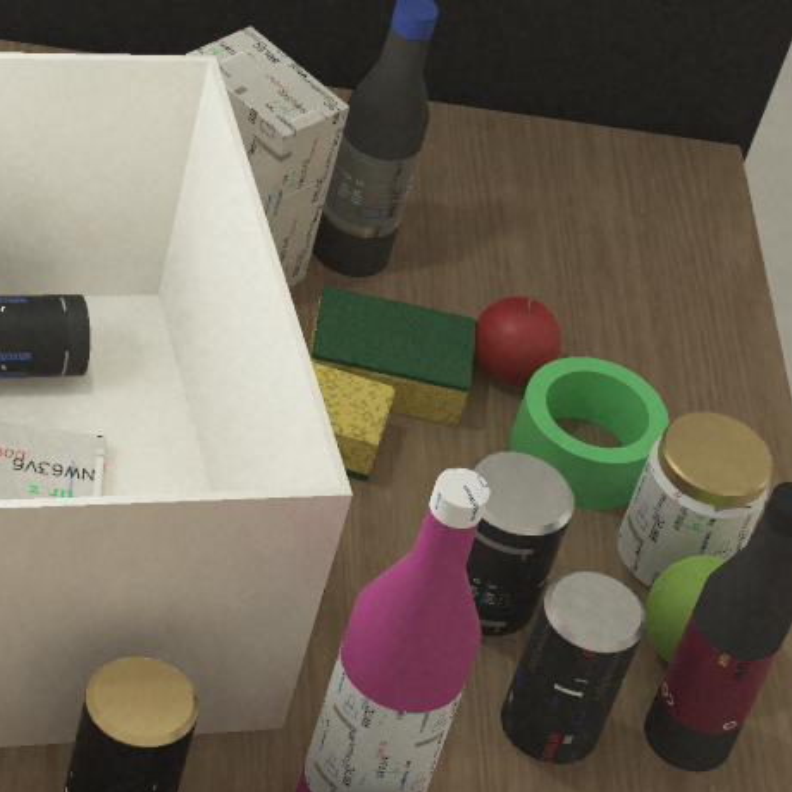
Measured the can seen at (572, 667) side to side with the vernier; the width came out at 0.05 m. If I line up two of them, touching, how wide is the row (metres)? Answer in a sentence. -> That comes to 0.1 m.
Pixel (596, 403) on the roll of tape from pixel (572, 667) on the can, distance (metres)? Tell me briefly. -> 0.26 m
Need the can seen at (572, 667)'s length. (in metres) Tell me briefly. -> 0.1 m end to end.
